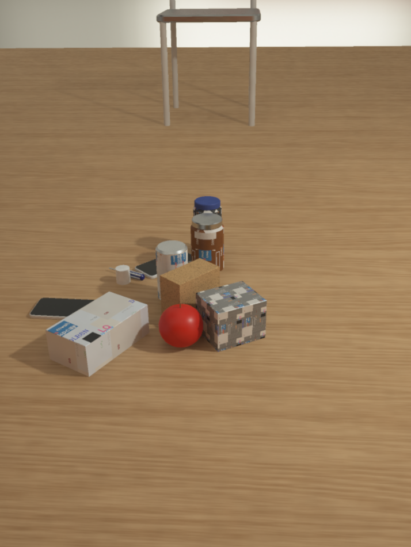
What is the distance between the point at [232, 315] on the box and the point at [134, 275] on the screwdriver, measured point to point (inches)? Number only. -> 14
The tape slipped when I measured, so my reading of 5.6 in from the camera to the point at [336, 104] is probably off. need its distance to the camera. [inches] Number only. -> 121.1
